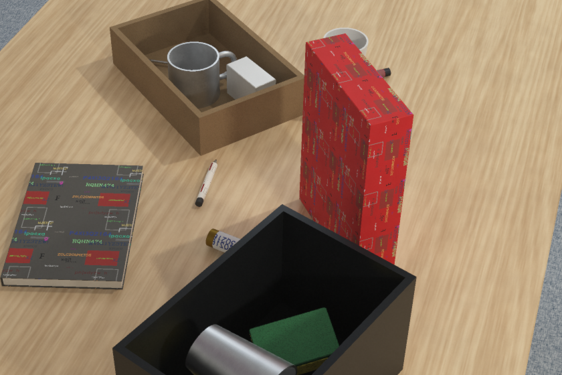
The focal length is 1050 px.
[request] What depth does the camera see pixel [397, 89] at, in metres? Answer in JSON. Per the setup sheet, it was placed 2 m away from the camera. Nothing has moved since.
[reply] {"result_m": 2}
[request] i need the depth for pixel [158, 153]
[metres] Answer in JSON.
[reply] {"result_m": 1.843}
